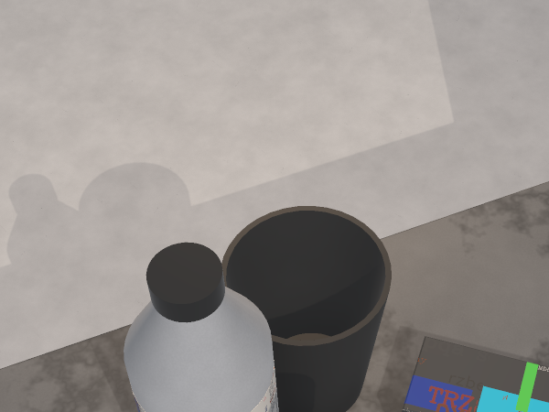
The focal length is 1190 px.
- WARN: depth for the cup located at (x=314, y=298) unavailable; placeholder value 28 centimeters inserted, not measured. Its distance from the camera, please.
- 64.1 centimeters
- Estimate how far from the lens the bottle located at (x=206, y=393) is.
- 49.4 centimeters
